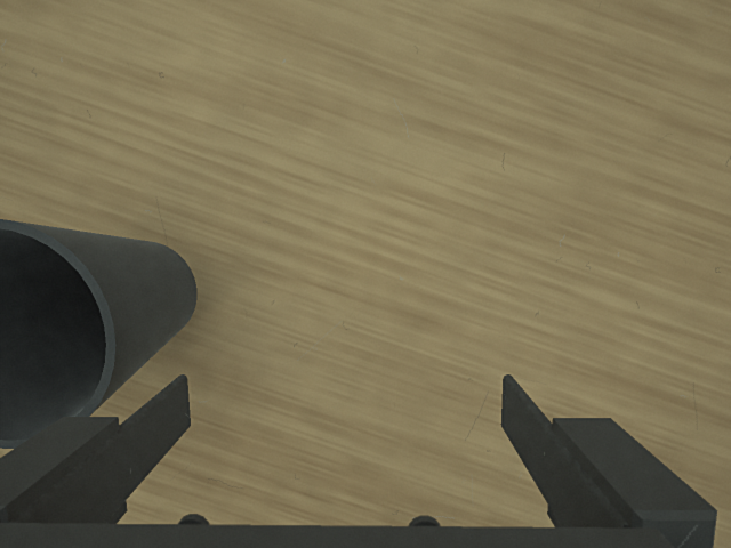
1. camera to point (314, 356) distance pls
The depth at point (314, 356) is 8.6 inches.
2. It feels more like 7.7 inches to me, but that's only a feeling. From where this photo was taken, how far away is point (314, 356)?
In camera coordinates, point (314, 356) has a depth of 8.6 inches.
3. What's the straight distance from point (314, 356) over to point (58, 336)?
Point (314, 356) and point (58, 336) are 4.5 inches apart.
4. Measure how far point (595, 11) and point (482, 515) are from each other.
Measured in 3D, the distance from point (595, 11) to point (482, 515) is 10 inches.
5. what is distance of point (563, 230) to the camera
Measured from the camera, point (563, 230) is 8.2 inches away.
